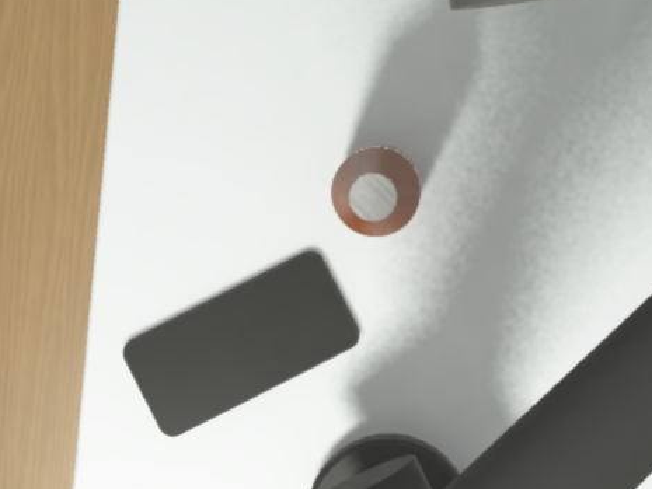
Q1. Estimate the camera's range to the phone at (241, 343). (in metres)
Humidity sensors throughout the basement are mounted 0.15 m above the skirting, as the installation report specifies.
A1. roughly 1.82 m

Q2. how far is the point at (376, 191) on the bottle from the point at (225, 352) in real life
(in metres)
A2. roughly 0.28 m

